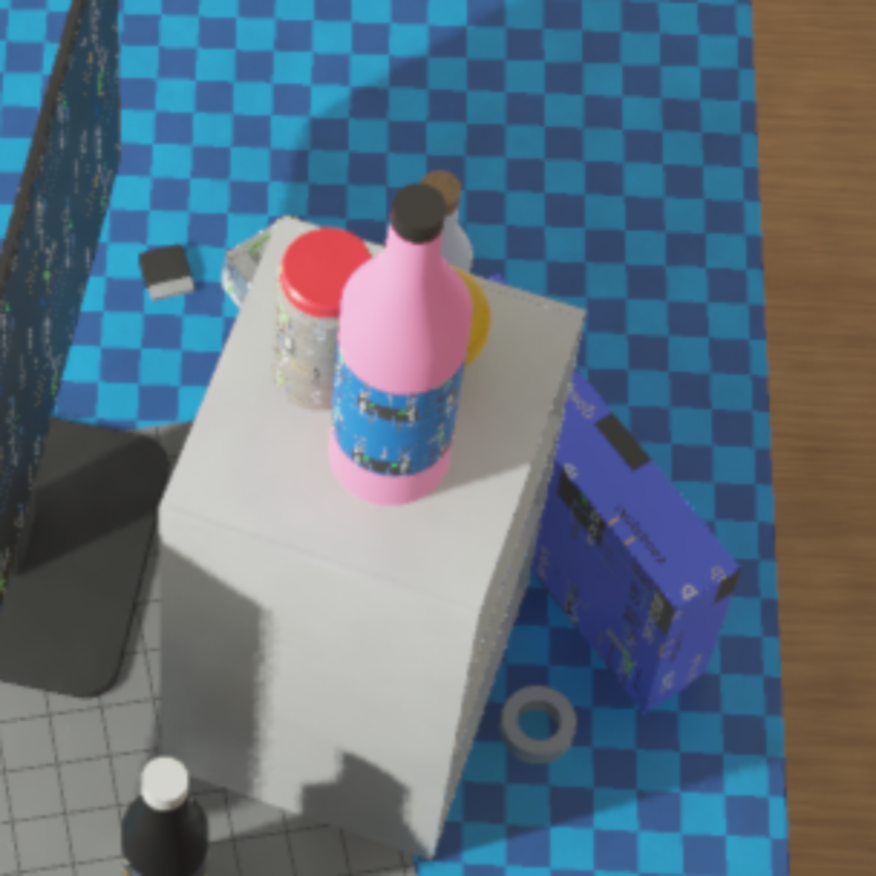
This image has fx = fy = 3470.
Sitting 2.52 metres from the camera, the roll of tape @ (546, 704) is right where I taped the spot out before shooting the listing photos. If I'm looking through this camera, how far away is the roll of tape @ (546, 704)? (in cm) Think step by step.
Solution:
Depth ≈ 252.0 cm (from the question)
Answer: 252.0 cm
